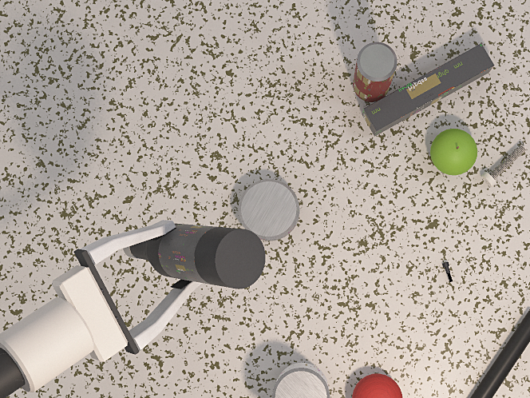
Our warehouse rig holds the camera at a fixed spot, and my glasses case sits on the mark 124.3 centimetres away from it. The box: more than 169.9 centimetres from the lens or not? No
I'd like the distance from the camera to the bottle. 91.8 centimetres
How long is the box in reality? 19.6 centimetres
